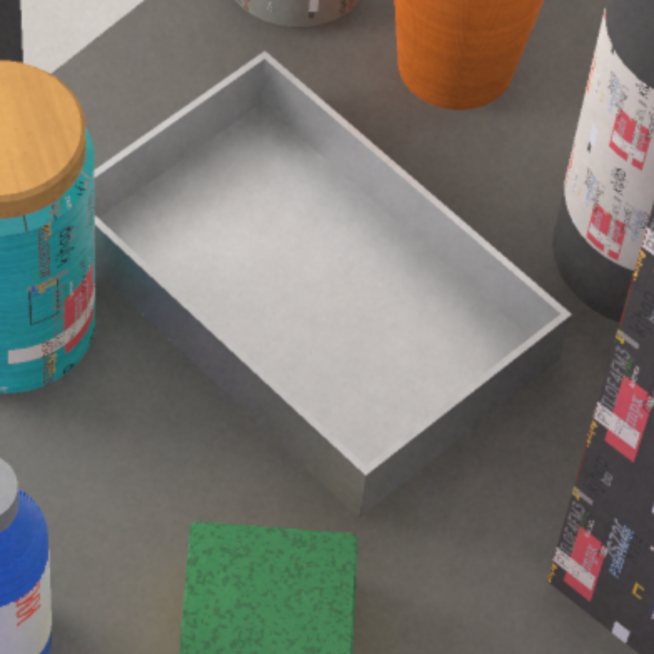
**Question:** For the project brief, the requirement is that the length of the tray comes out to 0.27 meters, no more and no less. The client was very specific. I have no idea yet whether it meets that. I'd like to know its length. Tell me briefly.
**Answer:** Probably 0.2 meters.

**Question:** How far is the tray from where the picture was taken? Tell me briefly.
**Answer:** About 1.23 meters from the camera.

